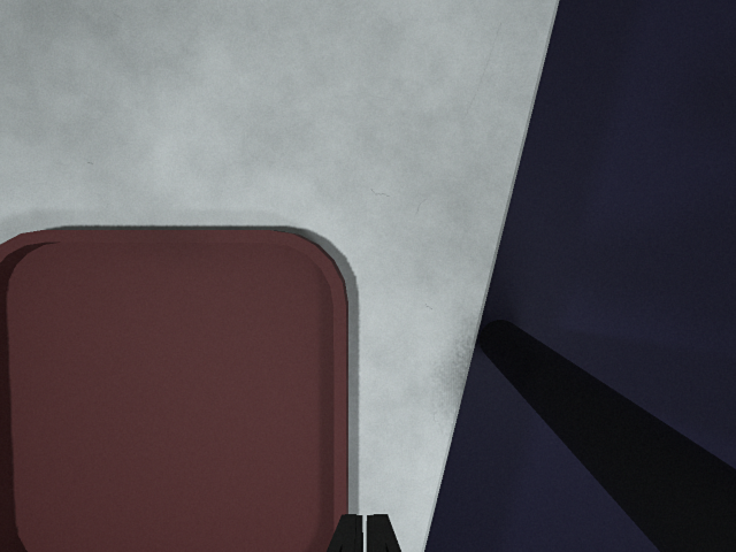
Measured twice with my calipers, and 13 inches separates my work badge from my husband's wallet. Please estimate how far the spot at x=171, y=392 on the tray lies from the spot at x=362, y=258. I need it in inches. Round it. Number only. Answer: 5
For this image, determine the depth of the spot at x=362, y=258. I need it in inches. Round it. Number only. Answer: 12
